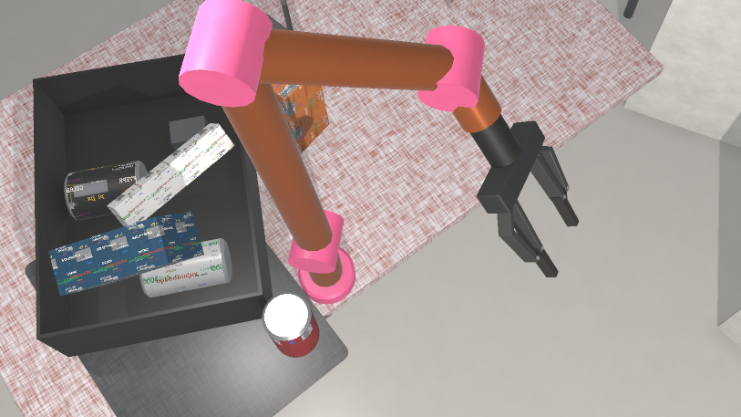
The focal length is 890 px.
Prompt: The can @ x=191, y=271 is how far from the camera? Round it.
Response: Somewhere near 1.28 meters.

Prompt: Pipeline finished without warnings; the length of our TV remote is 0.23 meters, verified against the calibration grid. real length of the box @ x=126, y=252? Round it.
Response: 0.19 meters end to end.

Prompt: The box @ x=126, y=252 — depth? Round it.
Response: It's roughly 1.17 meters from the lens.

